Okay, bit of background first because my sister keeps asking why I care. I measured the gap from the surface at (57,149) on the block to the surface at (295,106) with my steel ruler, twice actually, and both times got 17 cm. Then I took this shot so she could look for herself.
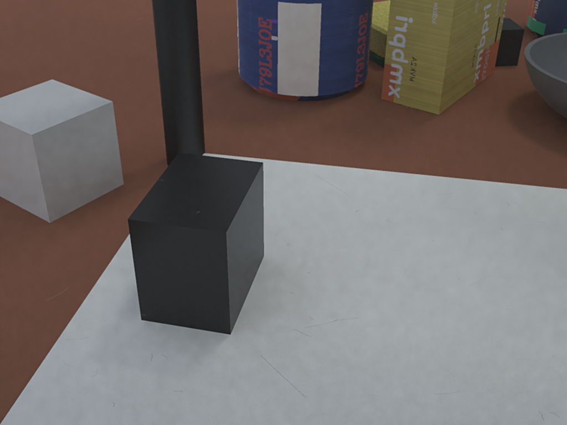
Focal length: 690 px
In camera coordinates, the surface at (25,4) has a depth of 61.7 cm.
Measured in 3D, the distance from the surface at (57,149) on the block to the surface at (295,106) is 17 cm.
